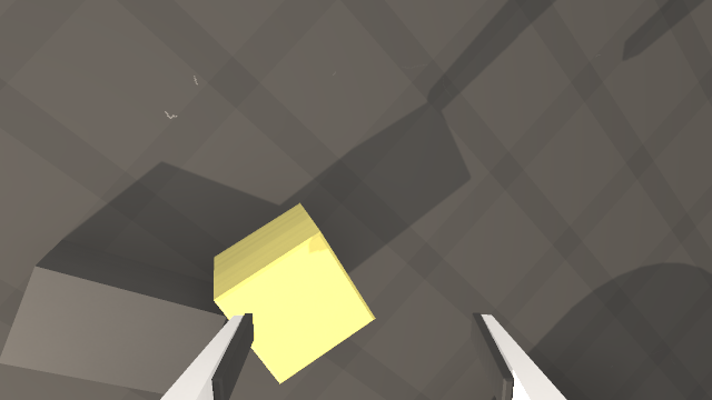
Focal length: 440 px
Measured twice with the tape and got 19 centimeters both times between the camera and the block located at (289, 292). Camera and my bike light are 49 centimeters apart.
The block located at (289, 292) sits 19 centimeters from the camera.
